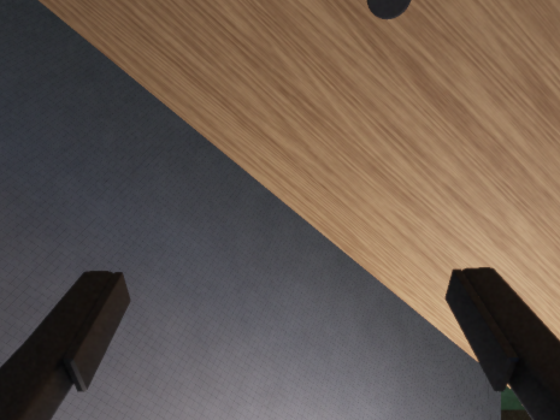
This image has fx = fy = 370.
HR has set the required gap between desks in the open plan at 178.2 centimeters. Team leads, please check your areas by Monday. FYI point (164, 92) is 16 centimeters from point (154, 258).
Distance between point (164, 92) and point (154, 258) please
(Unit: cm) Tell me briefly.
16 centimeters, as you mentioned.
